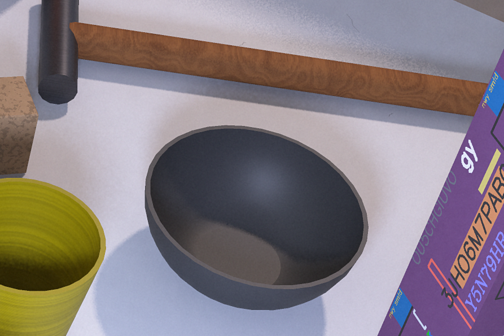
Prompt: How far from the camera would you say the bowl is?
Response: I'd estimate 1123mm.

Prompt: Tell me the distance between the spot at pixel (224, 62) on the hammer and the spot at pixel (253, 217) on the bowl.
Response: Close to 137mm.

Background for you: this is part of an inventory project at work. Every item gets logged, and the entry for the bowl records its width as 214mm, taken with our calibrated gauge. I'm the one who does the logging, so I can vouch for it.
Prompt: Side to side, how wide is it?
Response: 214mm wide.

